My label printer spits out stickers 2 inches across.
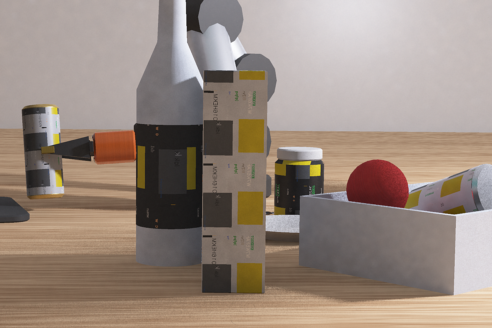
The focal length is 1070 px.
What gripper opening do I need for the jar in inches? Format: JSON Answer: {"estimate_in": 2.6}
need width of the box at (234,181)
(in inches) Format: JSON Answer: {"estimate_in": 2.3}
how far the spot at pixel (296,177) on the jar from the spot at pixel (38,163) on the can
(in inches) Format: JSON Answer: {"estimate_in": 14.7}
